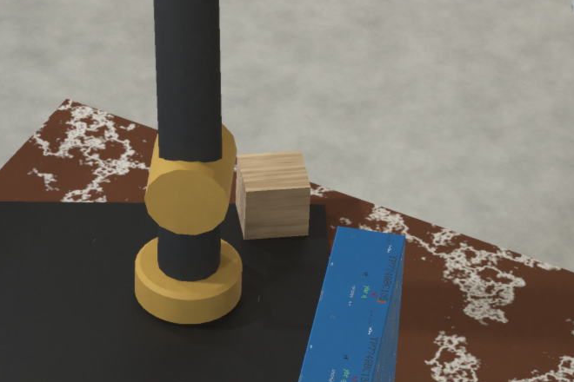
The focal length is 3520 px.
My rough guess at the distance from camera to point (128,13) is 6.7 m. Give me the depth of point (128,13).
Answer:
4.91 m
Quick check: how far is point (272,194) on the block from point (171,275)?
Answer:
0.13 m
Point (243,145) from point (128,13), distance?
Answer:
0.33 m
